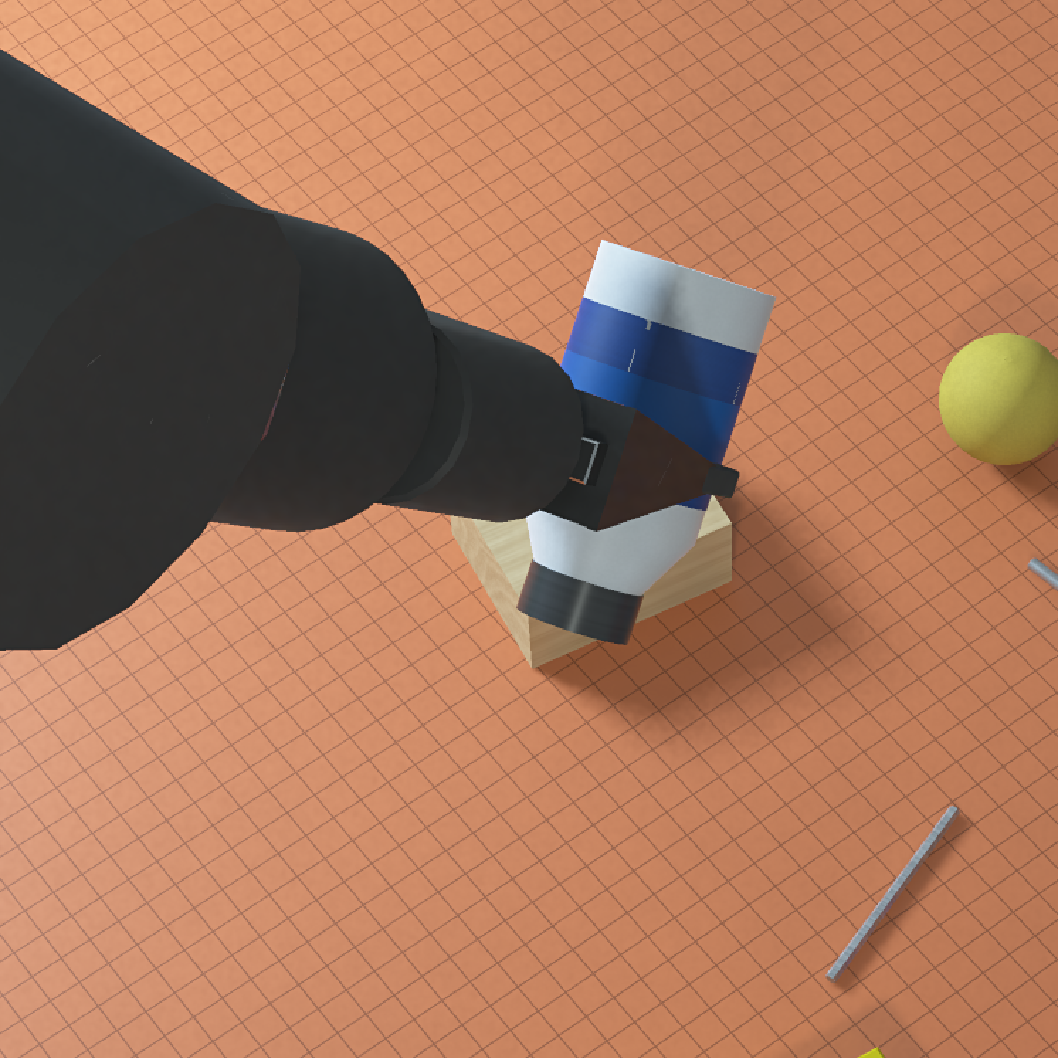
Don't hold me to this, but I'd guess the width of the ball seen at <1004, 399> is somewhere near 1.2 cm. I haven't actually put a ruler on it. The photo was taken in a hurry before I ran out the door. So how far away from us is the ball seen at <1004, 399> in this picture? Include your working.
Physical size ≈ 3.9 cm
Edge pixels: (958, 445), (1049, 354)
Apparent size = sqrt((1049 - 958)^2 + (445 - 354)^2) = 129 px
Focal length ≈ 3840 px
Distance from the camera = focal length * physical size / apparent size = 3840 * 3.9 / 129 = 116.1 cm
